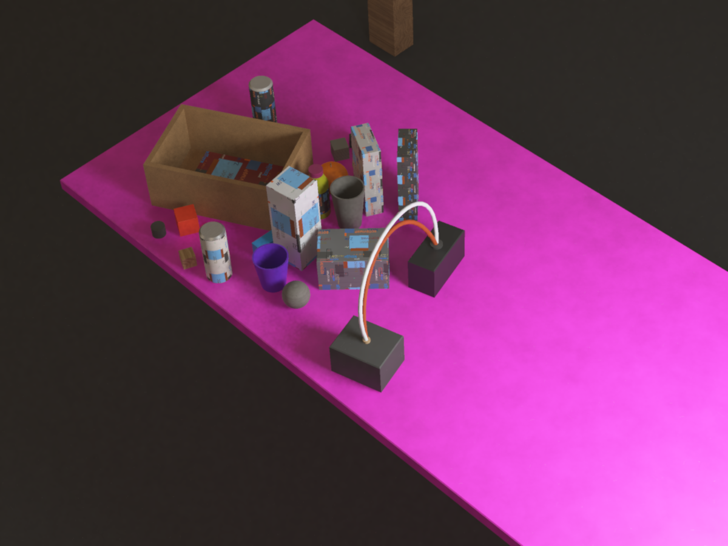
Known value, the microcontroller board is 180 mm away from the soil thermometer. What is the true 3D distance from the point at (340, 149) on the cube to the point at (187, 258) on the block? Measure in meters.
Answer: 0.44
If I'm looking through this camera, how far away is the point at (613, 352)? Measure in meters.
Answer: 2.8
